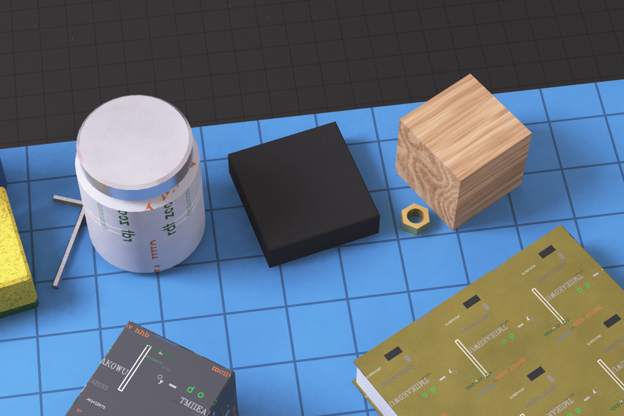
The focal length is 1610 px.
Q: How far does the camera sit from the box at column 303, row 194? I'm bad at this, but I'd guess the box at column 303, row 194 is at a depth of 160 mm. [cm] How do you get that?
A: Real span ≈ 7.3 cm
Edges: (246, 212), (360, 175)
Apparent span = √((360 − 246)² + (212 − 175)²) = 120 px
Depth = focal length × real span ÷ apparent span = 1610 × 7.3 ÷ 120 = 97.9 cm
